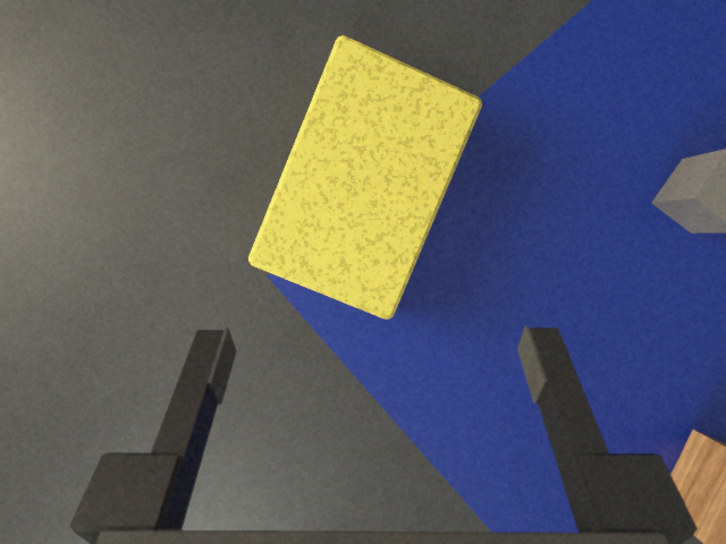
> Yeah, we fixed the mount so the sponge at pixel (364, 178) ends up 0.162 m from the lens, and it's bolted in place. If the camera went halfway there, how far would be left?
0.081 m
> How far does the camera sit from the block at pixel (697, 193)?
0.174 m
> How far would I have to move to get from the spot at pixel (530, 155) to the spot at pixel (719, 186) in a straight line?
0.072 m
